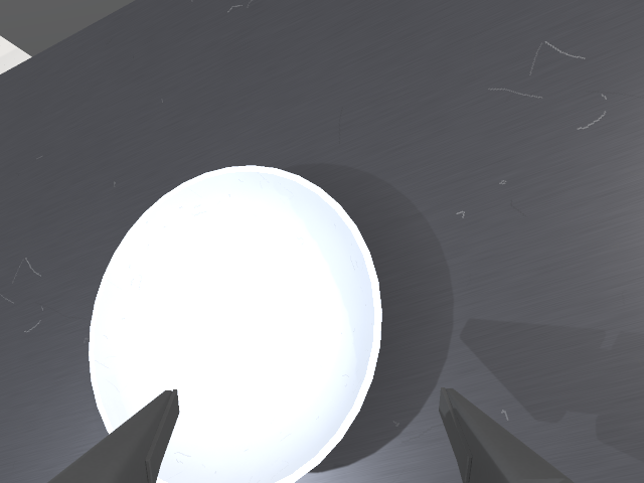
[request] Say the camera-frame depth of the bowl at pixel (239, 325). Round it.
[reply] The camera is 27 centimetres from the bowl at pixel (239, 325).
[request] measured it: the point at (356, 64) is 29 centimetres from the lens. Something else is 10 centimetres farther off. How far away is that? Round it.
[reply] It works out to 39 centimetres.
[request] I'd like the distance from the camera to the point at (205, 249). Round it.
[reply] It's 28 centimetres away.
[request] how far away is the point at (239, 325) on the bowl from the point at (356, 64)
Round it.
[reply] Straight line: 15 centimetres.
